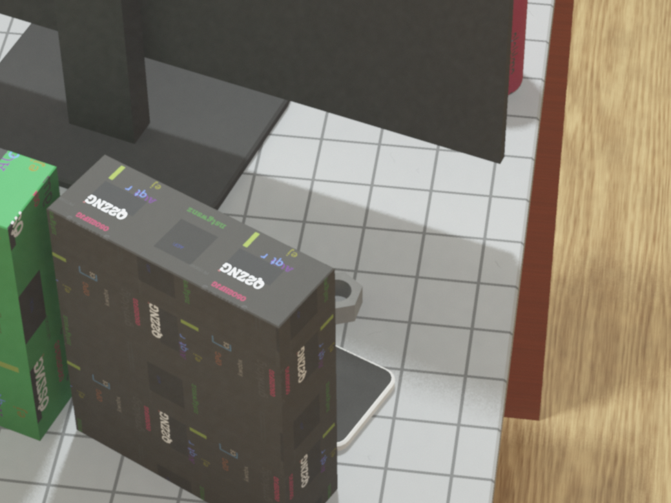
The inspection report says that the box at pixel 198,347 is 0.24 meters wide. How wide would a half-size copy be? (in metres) That comes to 0.12 meters.
